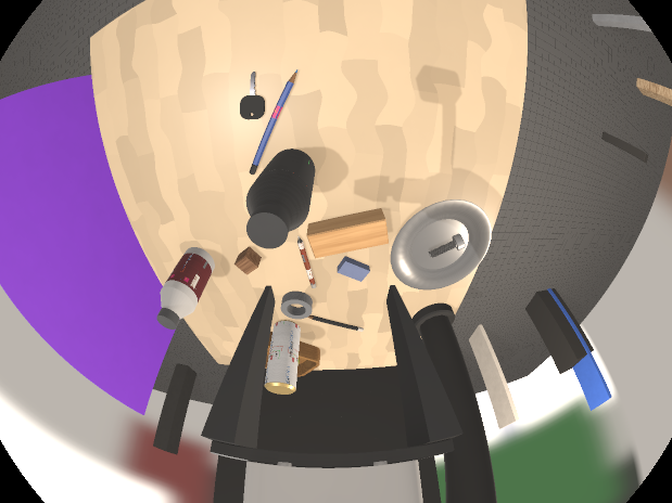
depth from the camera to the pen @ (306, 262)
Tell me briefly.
Maybe 340 millimeters.

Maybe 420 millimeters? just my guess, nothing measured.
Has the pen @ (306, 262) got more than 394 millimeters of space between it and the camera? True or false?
False.

